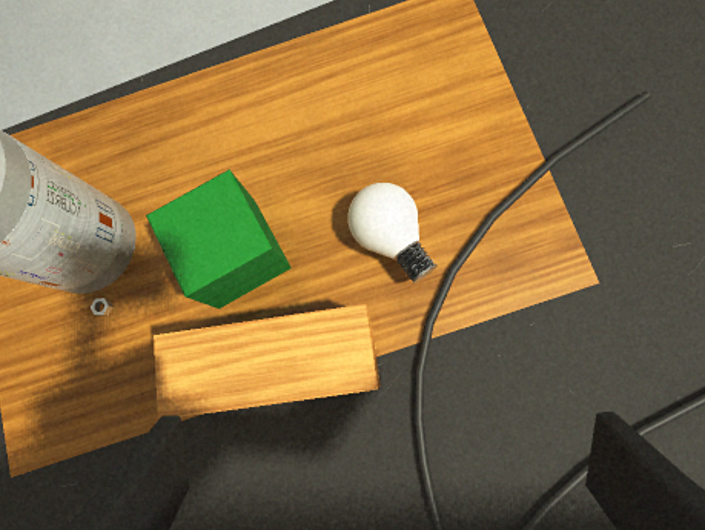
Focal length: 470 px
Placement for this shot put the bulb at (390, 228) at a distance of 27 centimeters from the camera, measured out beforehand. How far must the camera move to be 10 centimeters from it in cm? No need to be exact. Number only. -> 17
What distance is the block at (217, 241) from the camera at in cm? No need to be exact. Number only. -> 26
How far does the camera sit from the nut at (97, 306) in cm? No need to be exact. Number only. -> 31
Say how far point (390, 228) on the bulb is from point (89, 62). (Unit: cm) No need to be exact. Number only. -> 134
